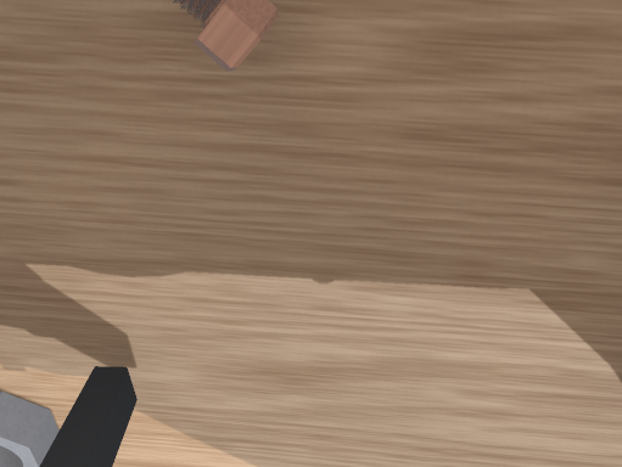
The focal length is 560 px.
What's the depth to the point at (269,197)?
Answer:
9.2 centimeters
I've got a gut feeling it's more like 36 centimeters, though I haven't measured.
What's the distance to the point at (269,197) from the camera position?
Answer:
9.2 centimeters
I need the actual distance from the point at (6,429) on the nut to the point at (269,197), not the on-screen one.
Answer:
8.2 centimeters
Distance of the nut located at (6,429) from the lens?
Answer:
12.1 centimeters
